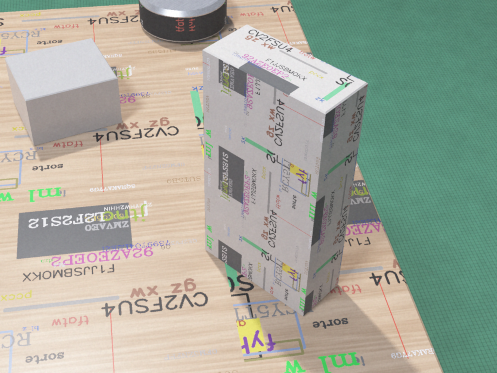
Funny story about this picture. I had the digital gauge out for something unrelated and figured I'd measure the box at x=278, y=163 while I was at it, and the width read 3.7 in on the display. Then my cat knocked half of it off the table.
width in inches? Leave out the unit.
3.7

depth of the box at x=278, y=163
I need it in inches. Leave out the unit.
18.1

